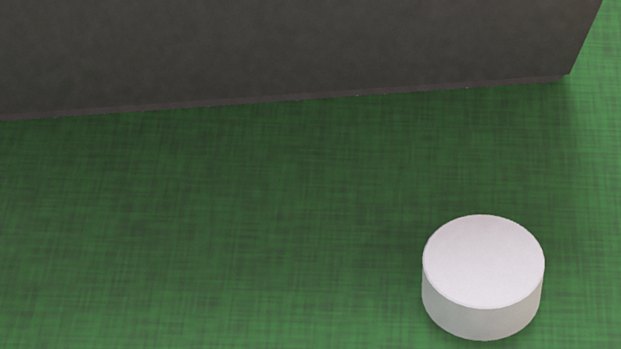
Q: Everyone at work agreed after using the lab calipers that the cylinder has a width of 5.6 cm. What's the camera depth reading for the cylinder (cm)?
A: 66 cm
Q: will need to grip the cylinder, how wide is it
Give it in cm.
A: 5.6 cm
